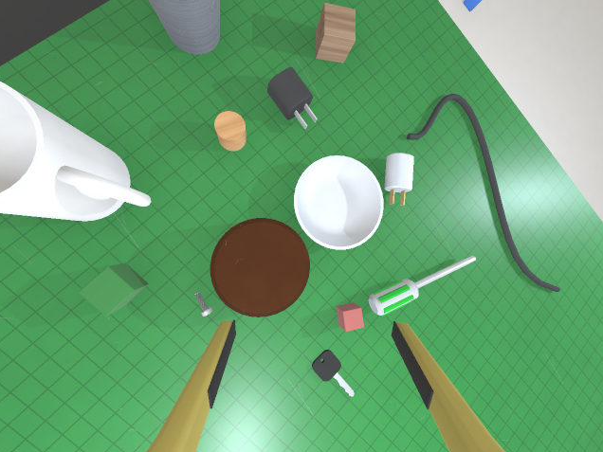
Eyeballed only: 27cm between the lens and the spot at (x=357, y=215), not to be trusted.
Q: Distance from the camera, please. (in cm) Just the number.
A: 25.5
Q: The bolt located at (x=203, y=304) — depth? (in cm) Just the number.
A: 21.7
